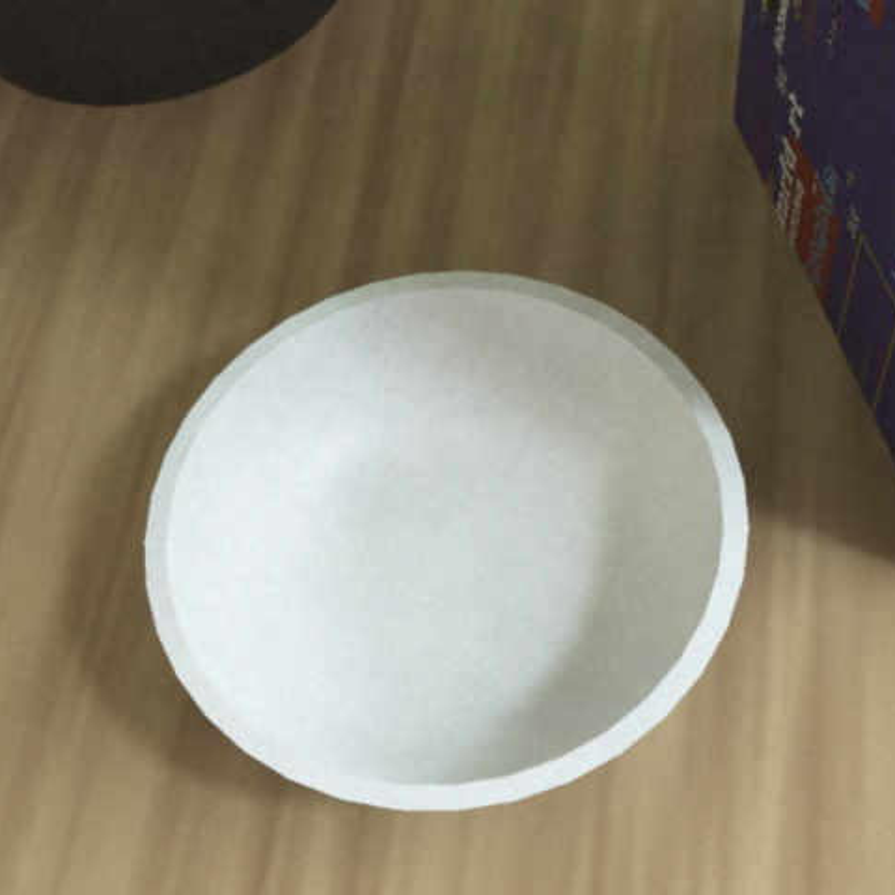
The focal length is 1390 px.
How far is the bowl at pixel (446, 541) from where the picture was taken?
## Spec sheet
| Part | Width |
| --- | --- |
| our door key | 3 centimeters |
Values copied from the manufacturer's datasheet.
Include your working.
Physical size ≈ 7.9 cm
Edges: (146, 540), (746, 540)
Size in the image = 746 - 146 = 600 px
Distance from the camera = focal length · physical size / size in the image = 1390 · 7.9 / 600 = 18.3 cm
